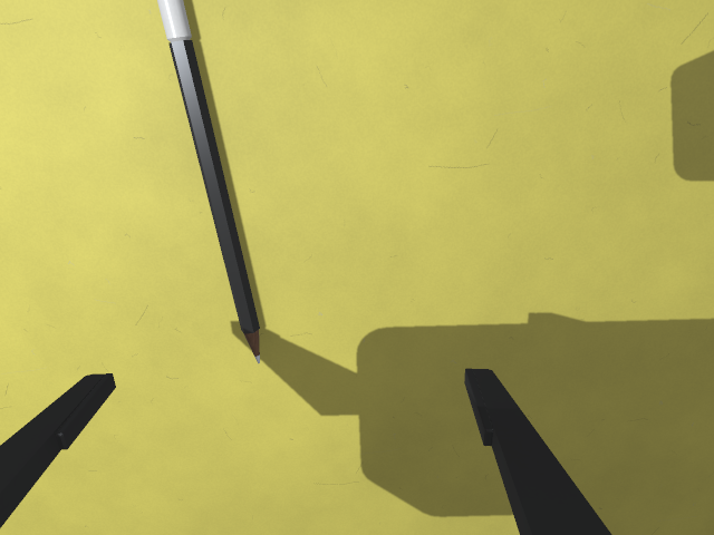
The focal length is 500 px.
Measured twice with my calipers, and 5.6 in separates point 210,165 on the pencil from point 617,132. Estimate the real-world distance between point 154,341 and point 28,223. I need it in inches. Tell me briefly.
2.5 in
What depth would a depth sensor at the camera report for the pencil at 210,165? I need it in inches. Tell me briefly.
6.7 in from the camera.
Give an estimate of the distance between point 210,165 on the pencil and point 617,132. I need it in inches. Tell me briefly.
5.6 in, as you mentioned.
